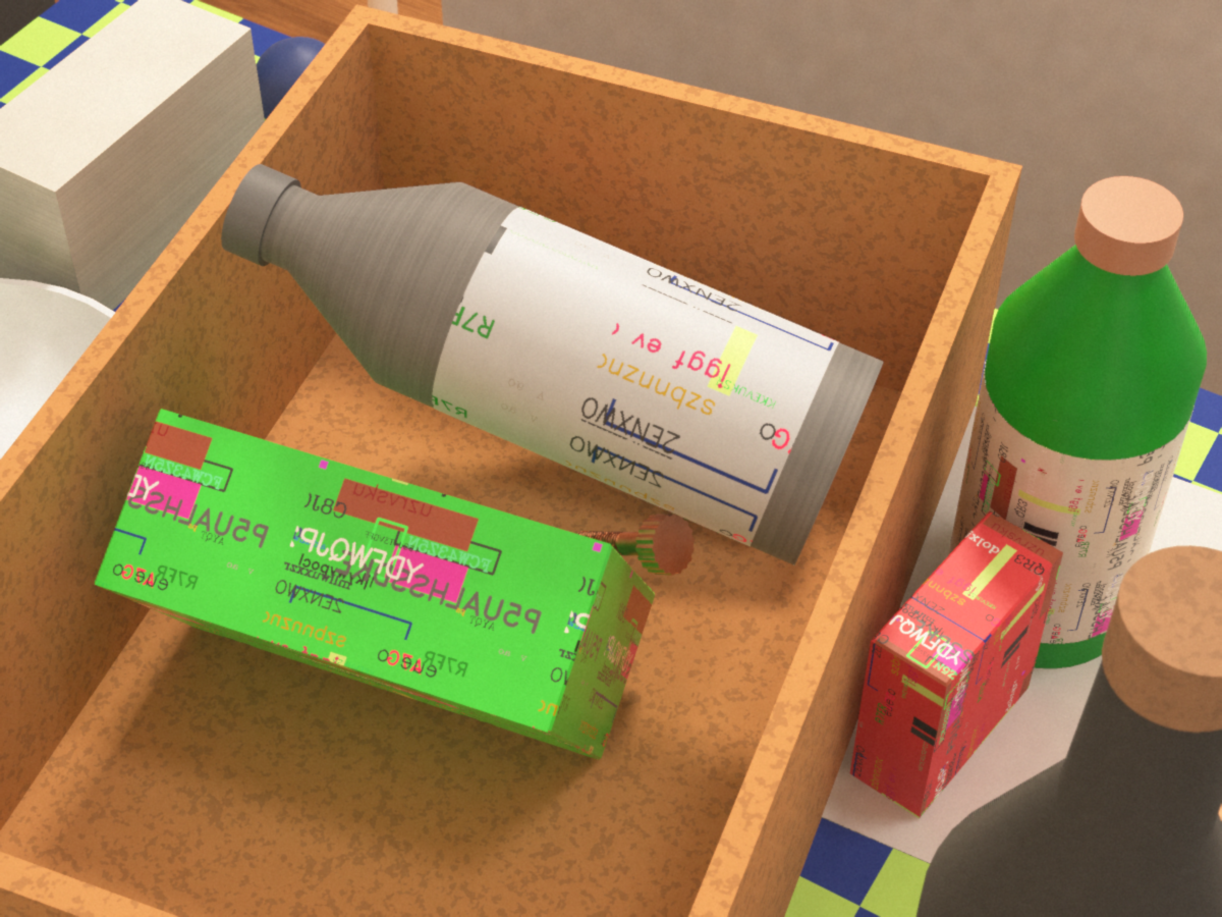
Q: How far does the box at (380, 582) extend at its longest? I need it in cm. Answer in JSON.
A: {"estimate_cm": 17.5}
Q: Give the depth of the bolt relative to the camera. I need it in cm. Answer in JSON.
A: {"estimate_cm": 65.4}
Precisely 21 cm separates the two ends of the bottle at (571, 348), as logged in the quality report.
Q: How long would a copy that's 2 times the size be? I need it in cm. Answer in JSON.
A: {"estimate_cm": 42}
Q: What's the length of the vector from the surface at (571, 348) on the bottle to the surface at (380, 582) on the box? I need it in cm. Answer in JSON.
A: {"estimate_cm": 9.7}
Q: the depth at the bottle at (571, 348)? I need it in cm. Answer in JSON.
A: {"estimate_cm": 63.5}
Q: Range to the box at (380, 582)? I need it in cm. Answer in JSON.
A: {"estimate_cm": 65.8}
